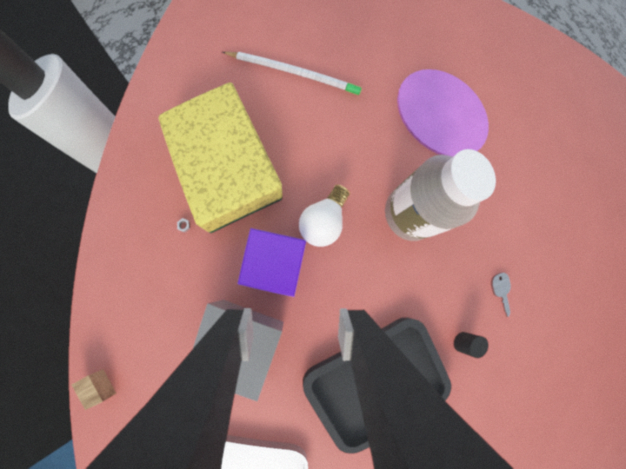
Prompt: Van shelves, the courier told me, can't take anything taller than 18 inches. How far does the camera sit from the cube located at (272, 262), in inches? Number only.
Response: 8

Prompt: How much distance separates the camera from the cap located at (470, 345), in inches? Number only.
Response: 8.3

